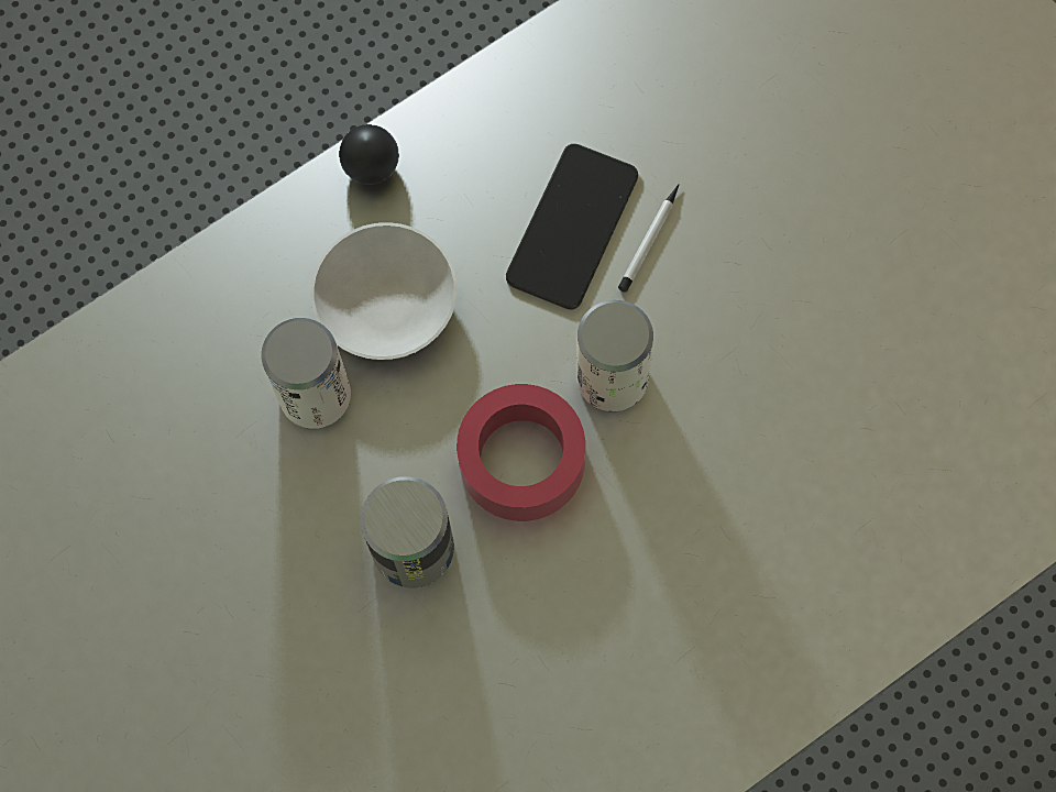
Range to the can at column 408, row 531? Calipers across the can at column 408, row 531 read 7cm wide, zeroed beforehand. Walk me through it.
True span = 7.0 cm, as given
Edges: (368, 548), (448, 516)
Span in pixels = √((448 - 368)² + (548 - 516)²) = 86 px
Focal length ≈ 2000 px
Distance from the camera = focal length × true span / span in pixels = 2000 × 7.0 / 86 = 162.8 cm
